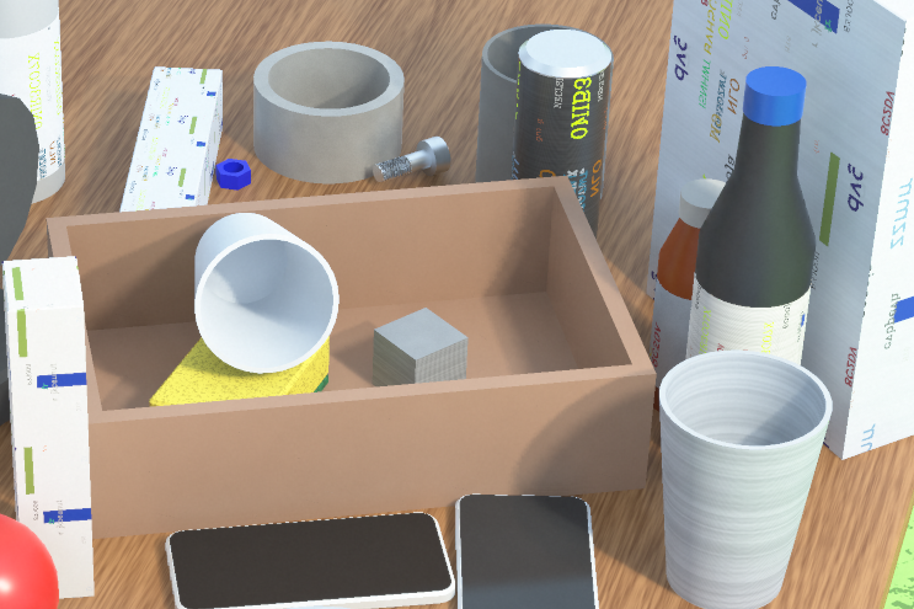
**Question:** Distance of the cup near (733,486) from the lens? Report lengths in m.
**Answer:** 1.51 m

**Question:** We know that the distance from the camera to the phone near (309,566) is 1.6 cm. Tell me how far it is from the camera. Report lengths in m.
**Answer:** That 1.6 cm doesn't fit this picture. I'd estimate 1.59 m.

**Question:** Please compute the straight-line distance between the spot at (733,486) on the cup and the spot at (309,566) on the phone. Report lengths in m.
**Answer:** 0.22 m

